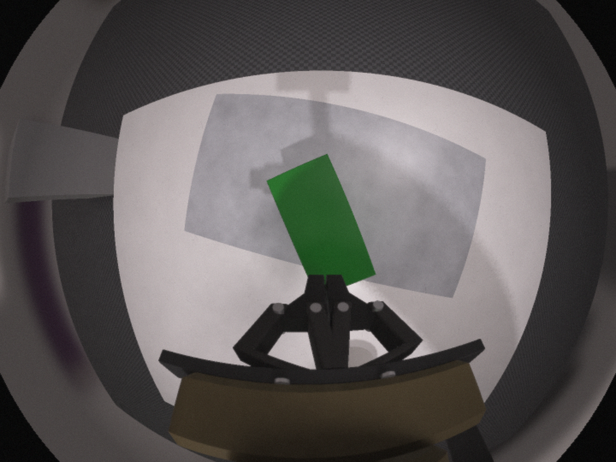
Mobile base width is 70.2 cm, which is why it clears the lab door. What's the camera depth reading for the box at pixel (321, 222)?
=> 15.1 cm
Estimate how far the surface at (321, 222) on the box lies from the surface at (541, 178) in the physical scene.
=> 41.4 cm
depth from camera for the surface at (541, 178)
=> 19.8 cm
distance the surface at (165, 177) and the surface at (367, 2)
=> 199.4 cm
